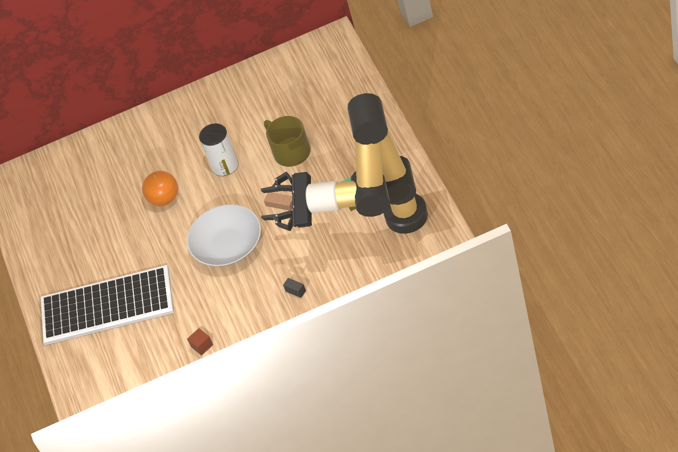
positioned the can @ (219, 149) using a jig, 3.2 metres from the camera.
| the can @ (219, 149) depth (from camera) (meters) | 3.2 |
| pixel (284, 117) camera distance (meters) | 3.2 |
